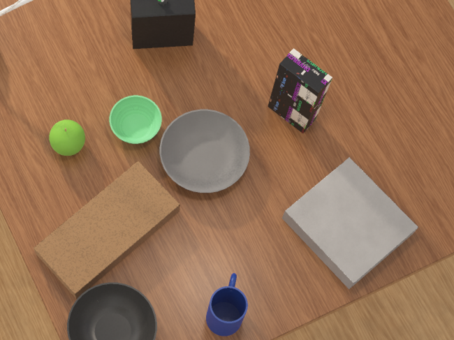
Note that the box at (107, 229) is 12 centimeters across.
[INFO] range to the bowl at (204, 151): 179 centimeters
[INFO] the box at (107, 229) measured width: 12 centimeters
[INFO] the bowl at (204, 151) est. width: 17 centimeters
